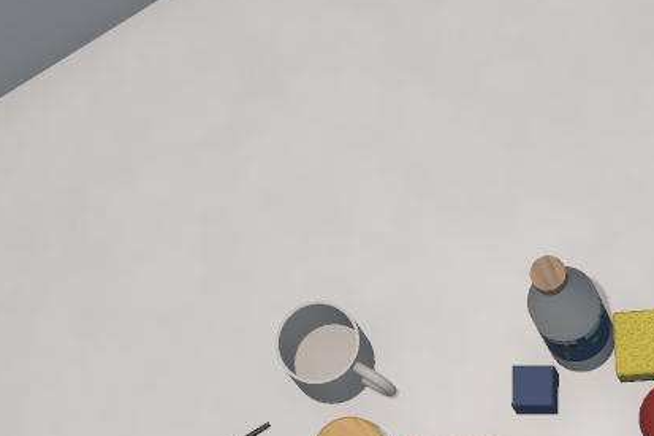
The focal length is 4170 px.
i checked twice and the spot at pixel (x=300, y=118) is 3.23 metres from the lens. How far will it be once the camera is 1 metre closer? 2.23 metres
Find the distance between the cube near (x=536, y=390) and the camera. 3.11 metres
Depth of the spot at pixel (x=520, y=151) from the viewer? 3.19 metres
